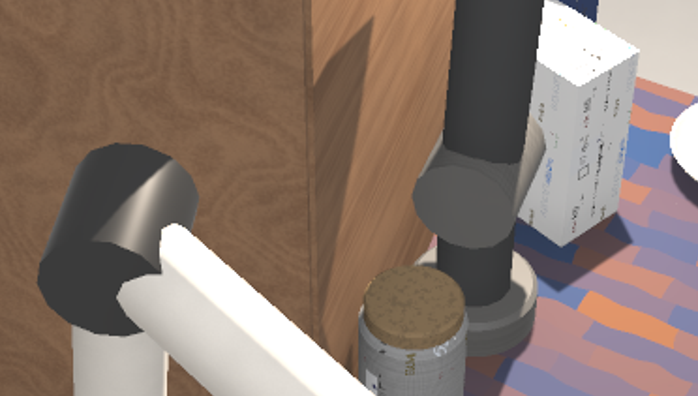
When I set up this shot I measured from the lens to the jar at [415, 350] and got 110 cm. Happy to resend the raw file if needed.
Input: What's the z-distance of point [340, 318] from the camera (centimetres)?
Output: 109.6 cm
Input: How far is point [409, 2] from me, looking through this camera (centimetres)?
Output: 110.4 cm
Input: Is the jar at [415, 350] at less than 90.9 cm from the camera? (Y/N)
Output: N
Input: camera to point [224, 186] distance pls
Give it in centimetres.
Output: 98.3 cm
